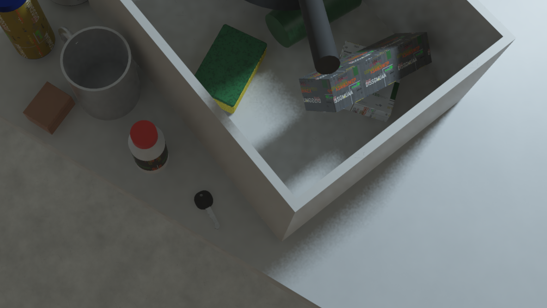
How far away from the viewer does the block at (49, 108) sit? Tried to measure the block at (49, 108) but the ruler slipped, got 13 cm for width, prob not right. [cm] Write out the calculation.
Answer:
Actual span ≈ 4.4 cm
Edge pixels: (35, 96), (63, 118)
Span in pixels = √((63 - 35)² + (118 - 96)²) = 36 px
Focal length ≈ 690 px
Distance = focal length · actual span / span in pixels = 690 · 4.4 / 36 = 84.3 cm
